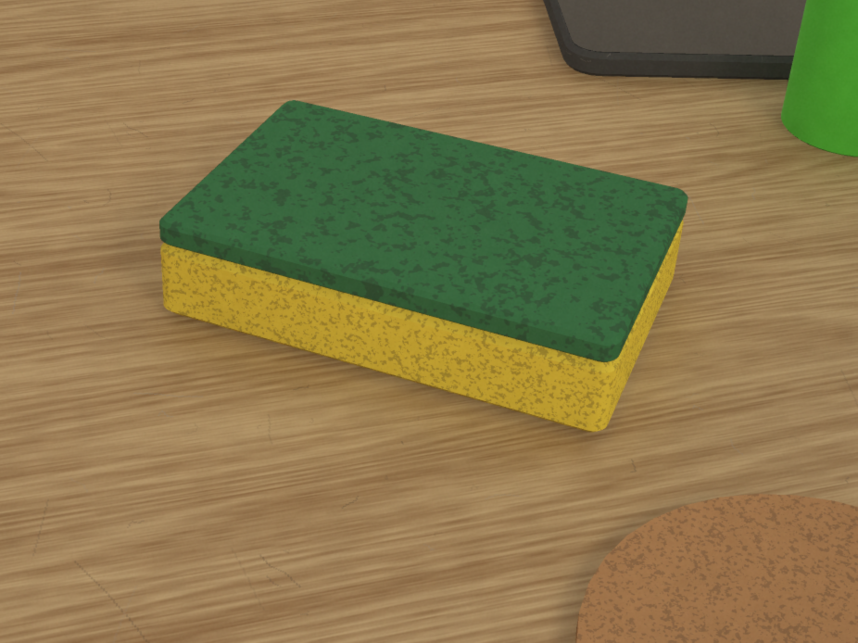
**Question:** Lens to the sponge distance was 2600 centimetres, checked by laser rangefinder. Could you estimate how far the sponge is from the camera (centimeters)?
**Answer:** Roughly 31.3 centimetres. The 2600 centimetres figure must have the wrong number or unit.

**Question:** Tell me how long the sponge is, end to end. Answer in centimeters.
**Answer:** 11.1 centimetres

